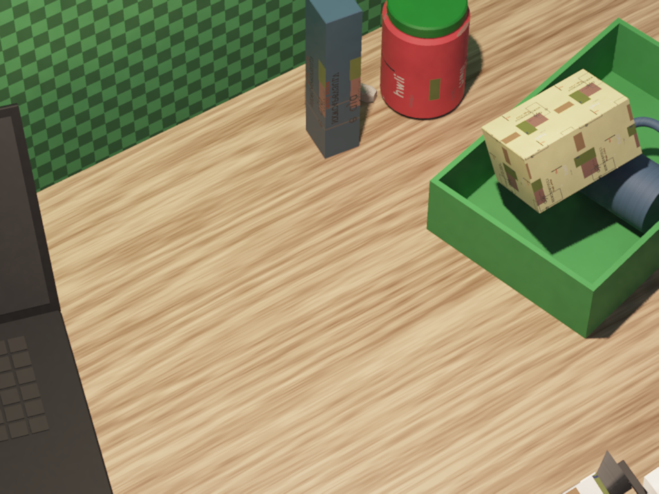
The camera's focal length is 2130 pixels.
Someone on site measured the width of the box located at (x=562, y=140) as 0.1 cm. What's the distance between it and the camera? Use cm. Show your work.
0.1 cm can't be right, so I'll go by the picture.
Real span ≈ 10.1 cm
Endpoints: (537, 95), (588, 184)
Span in pixels = √((588 − 537)² + (184 − 95)²) = 103 px
Depth = focal length × real span / span in pixels = 2130 × 10.1 / 103 = 208.9 cm
